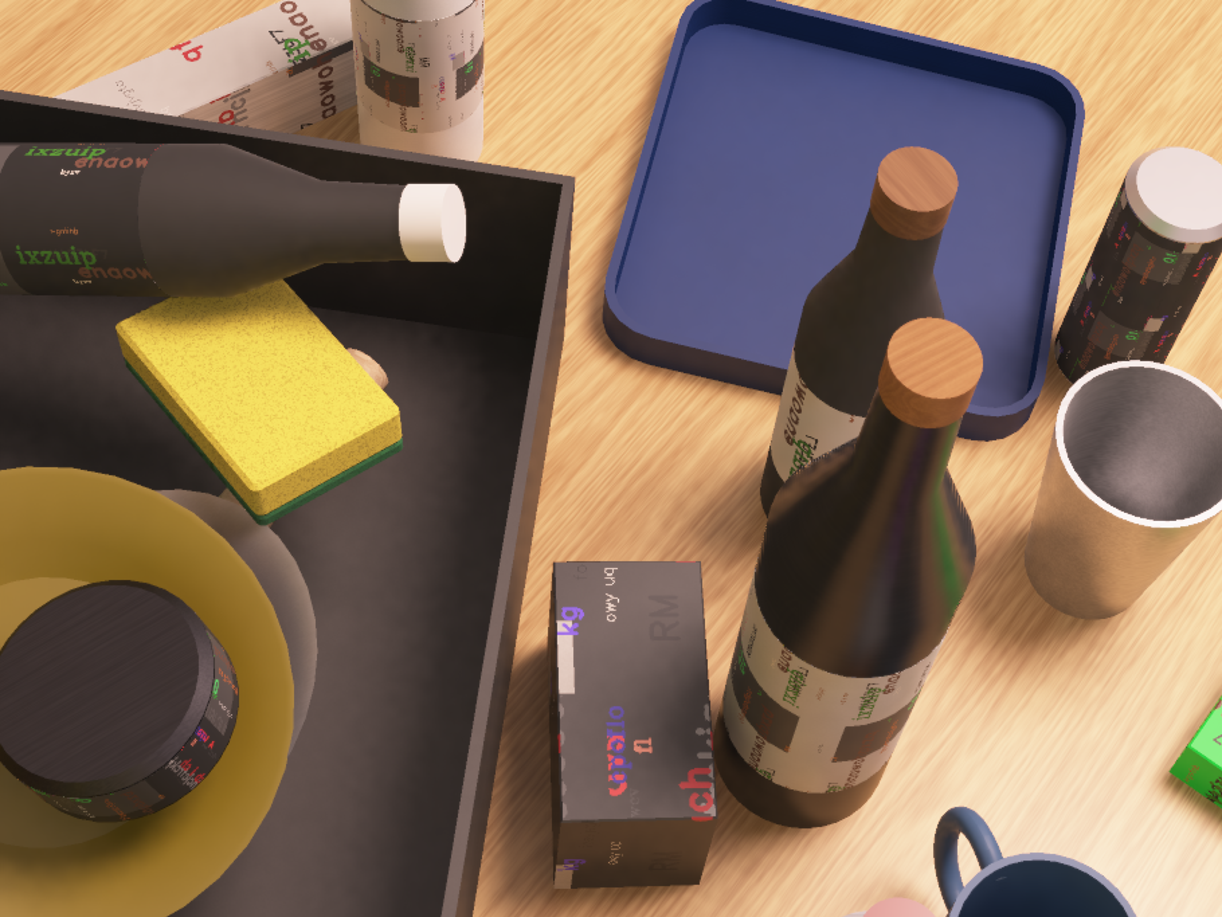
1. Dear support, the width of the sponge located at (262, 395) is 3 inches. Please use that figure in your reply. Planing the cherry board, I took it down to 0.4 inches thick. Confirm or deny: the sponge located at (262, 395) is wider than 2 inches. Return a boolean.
True
